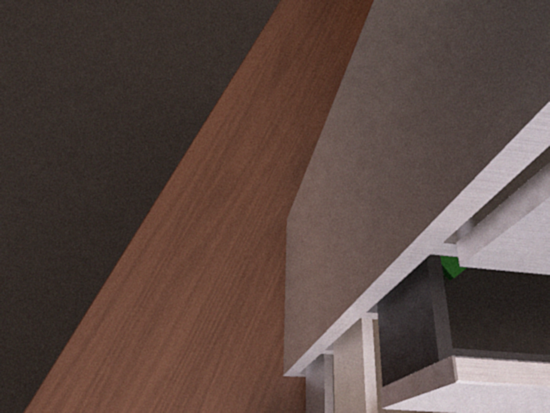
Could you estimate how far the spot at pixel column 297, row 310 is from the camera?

516 millimetres

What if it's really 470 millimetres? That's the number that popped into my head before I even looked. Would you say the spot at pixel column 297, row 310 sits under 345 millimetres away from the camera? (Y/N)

N

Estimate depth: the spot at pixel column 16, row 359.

1245 millimetres

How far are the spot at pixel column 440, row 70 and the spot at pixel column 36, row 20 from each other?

1857 millimetres

